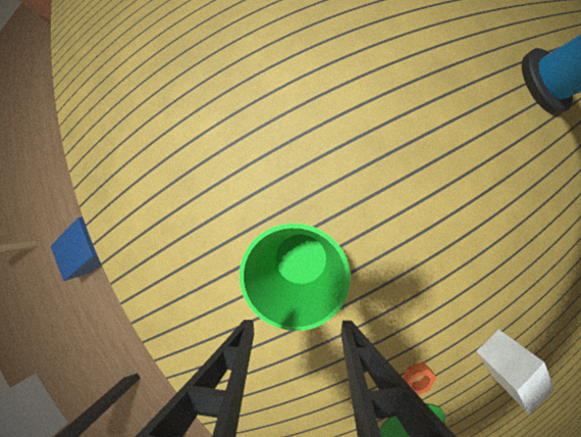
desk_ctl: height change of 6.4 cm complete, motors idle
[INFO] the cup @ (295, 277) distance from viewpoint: 25 cm.
